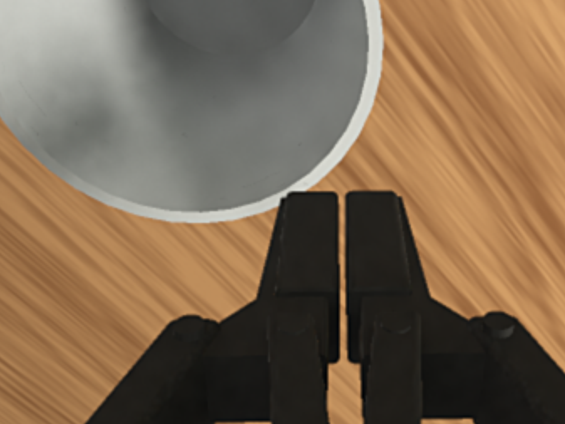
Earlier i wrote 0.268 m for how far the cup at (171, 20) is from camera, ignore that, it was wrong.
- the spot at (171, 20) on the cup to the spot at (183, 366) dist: 0.153 m
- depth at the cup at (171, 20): 0.236 m
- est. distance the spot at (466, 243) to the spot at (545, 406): 0.181 m
